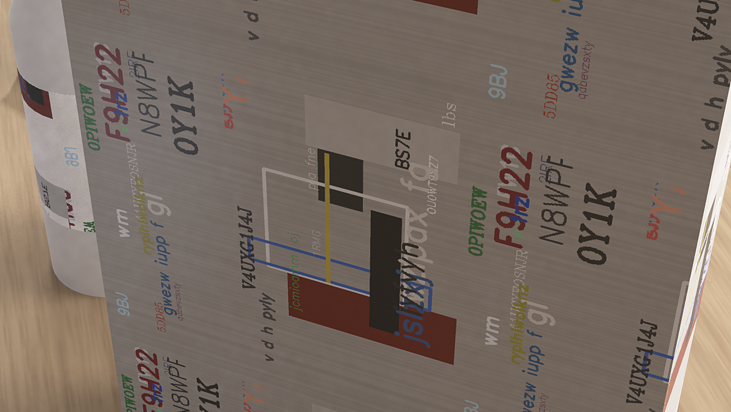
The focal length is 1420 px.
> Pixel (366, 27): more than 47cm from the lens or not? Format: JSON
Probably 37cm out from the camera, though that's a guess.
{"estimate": false}
